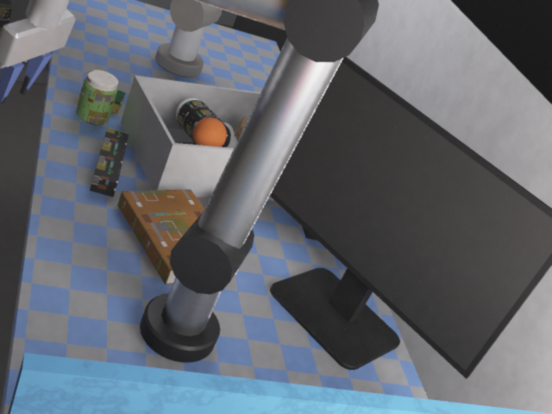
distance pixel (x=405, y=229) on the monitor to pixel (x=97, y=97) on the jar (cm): 72
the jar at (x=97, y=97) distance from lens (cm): 153.4
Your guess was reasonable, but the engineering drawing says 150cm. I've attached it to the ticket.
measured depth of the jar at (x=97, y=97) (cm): 150
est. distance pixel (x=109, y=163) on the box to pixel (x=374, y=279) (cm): 54.1
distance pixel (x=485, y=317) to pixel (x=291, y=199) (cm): 40.9
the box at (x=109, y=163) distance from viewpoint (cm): 138.9
